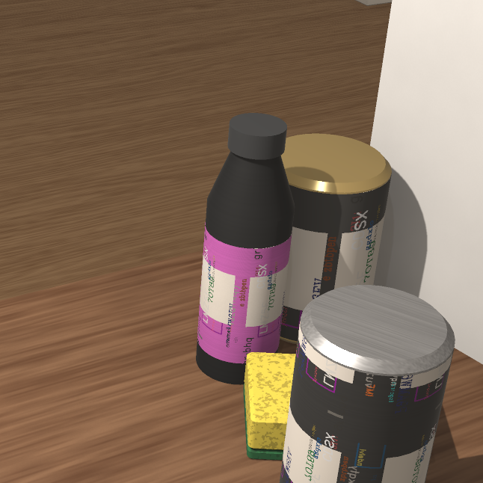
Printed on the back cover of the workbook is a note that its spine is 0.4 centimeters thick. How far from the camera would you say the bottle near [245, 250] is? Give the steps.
True span ≈ 15.5 cm
Endpoints: (232, 384), (260, 113)
Apparent span = √((260 − 232)² + (384 − 113)²) = 272 px
Focal length ≈ 1110 px
Depth = focal length × true span ÷ apparent span = 1110 × 15.5 ÷ 272 = 63.3 cm
